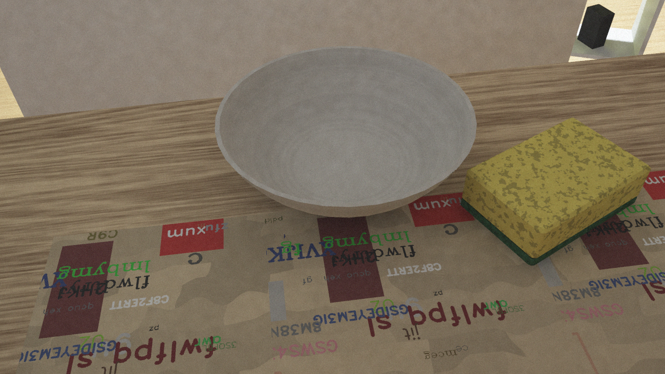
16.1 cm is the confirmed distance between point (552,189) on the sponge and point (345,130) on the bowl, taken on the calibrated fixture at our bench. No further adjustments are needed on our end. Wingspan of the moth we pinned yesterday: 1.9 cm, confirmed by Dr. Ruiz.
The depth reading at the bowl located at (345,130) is 44.7 cm.
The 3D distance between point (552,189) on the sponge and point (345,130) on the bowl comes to 16.1 cm.
